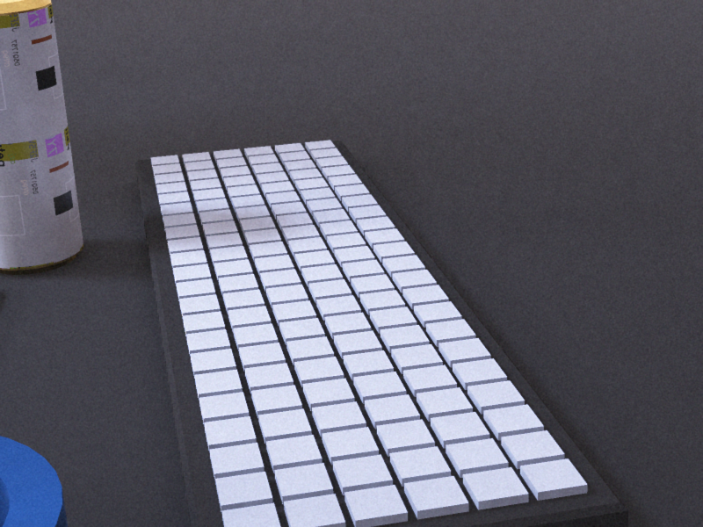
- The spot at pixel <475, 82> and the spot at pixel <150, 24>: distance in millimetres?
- 452 mm.
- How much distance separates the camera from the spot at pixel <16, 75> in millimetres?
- 565 mm.
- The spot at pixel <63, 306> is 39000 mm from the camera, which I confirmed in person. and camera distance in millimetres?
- It looks closer to 562 mm, so I'd double-check that 39000 mm.
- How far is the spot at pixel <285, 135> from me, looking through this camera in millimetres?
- 828 mm.
